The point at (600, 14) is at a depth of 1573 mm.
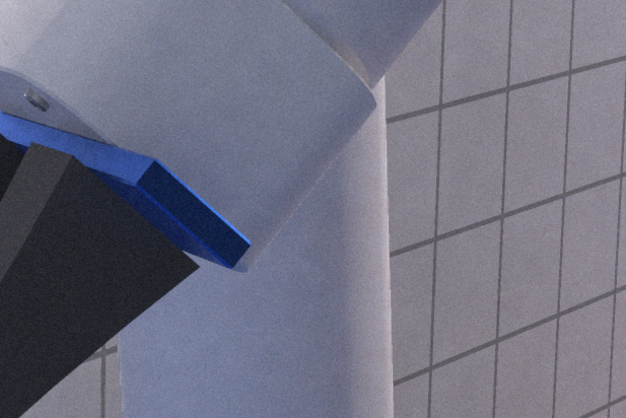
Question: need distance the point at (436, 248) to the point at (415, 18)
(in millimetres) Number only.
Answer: 793

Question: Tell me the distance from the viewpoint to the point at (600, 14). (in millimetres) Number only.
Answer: 1573

